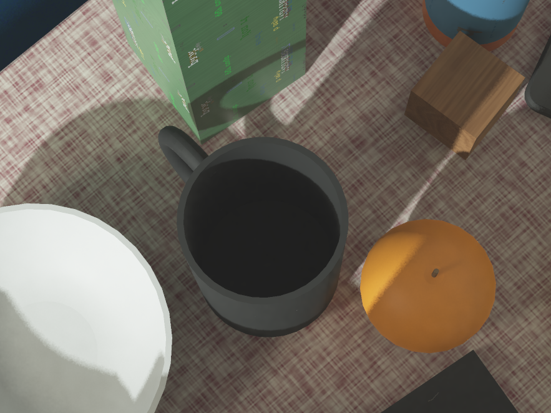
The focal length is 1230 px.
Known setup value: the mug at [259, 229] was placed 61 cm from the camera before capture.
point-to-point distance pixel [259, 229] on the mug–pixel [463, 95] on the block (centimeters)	11.8
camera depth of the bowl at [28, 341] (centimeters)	59.9
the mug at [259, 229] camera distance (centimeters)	61
